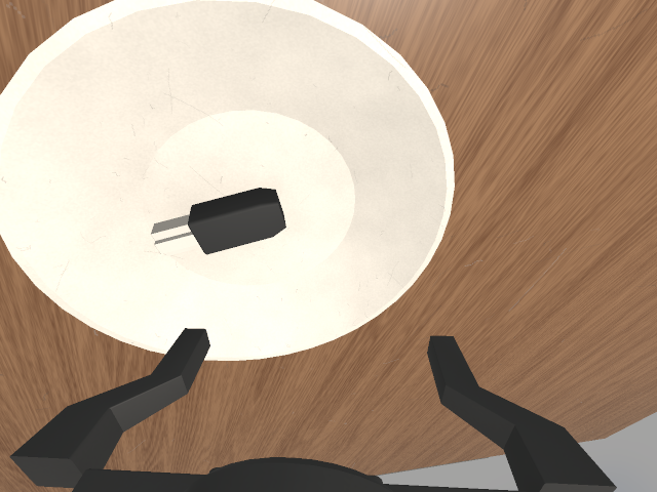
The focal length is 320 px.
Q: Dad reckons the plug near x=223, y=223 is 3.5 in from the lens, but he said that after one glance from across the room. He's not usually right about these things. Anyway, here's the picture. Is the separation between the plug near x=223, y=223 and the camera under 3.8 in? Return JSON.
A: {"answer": false}
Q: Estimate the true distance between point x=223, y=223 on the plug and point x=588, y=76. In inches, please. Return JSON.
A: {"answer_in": 6.1}
